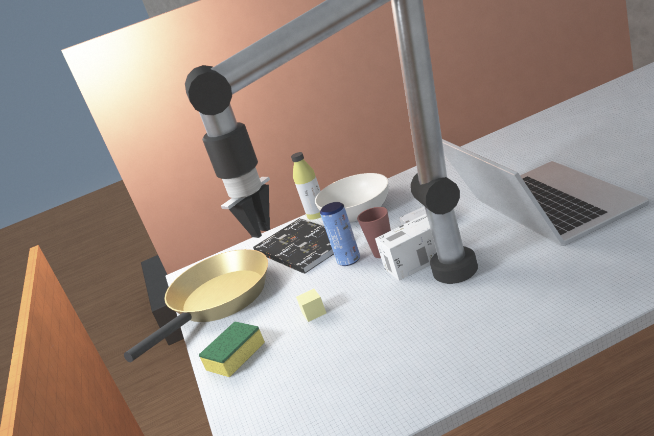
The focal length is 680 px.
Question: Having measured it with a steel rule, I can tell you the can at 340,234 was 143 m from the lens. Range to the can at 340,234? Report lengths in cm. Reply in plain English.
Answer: I think there's been a mix-up: it looks like 143 centimeters, not 143 m.

